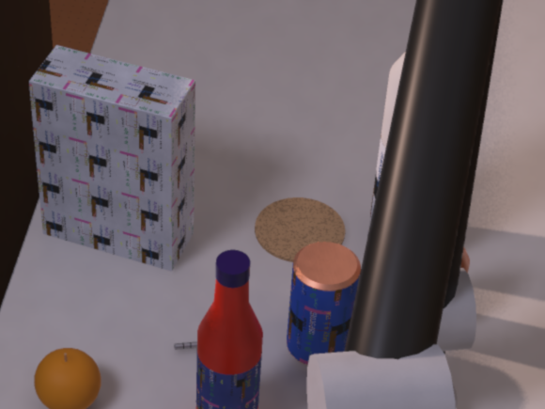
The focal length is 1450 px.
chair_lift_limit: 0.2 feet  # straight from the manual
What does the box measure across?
0.5 feet

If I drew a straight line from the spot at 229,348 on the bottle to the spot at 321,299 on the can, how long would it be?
0.5 feet

